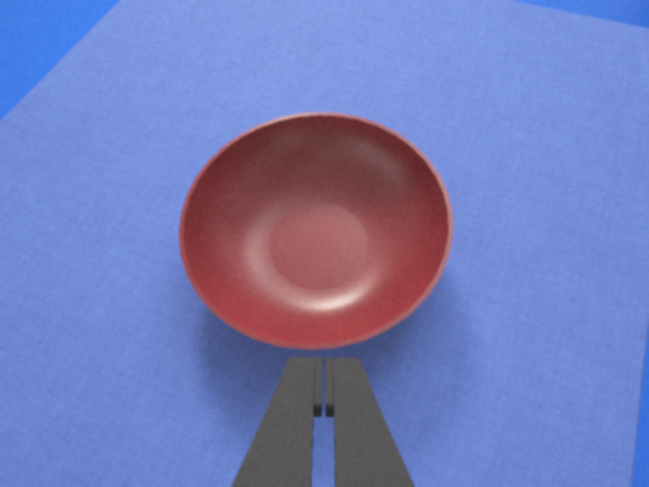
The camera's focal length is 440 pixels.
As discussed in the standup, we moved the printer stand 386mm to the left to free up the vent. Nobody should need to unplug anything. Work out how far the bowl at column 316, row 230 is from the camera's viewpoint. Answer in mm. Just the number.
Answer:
338
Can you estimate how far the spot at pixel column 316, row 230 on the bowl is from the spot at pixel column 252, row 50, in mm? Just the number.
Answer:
222
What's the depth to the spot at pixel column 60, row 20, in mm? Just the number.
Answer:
1788
